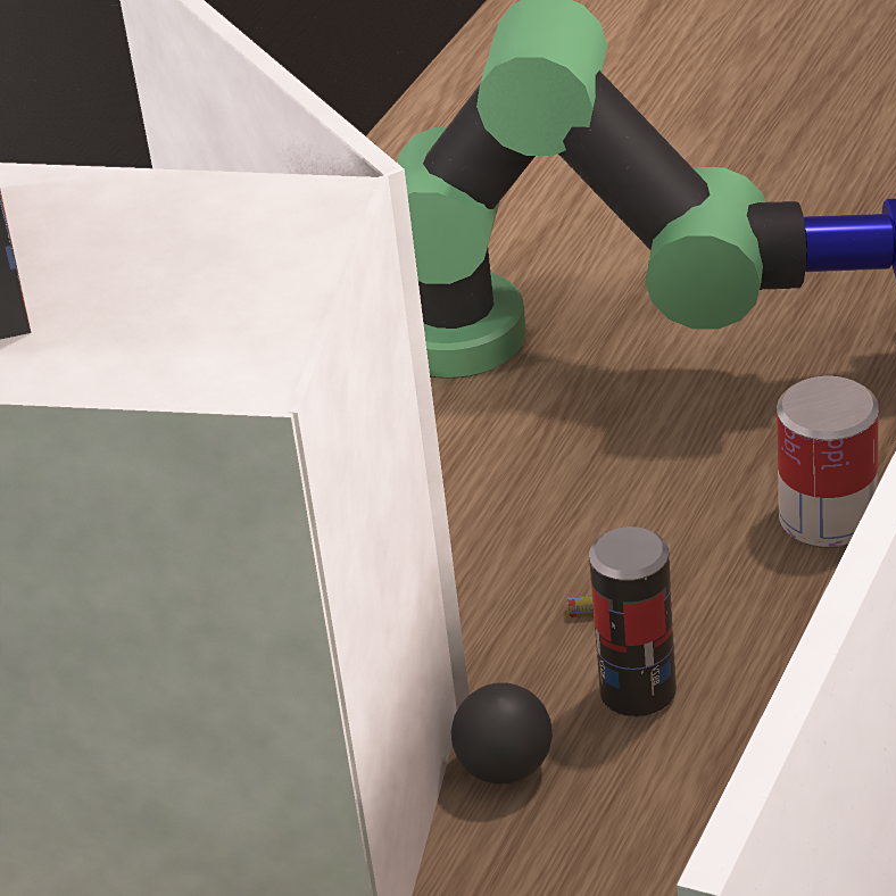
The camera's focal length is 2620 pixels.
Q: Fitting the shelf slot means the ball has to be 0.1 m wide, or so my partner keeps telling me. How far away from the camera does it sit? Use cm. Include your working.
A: Physical size ≈ 6.5 cm
Opposite edges: (456, 755), (546, 711)
Size in pixels = √((546 - 456)² + (755 - 711)²) = 100 px
Depth = focal length × physical size / size in pixels = 2620 × 6.5 / 100 = 170.3 cm
